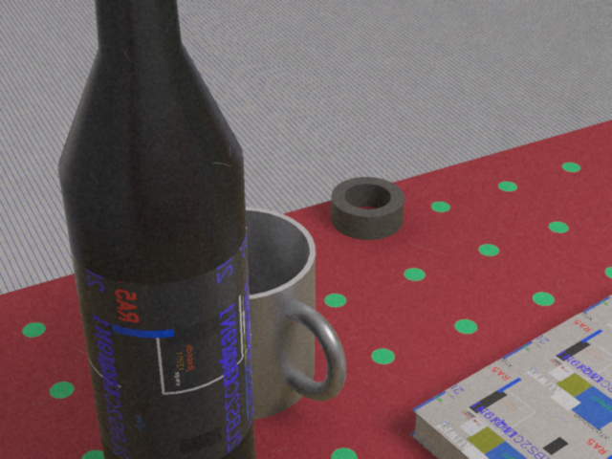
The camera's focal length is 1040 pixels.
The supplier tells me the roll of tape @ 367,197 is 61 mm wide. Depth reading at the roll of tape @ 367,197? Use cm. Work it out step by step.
Real size = 6.1 cm (from the question)
Edge pixels: (331, 208), (403, 208)
Apparent size = 403 − 331 = 72 px
Depth = focal length × real size / apparent size = 1040 × 6.1 / 72 = 88.1 cm
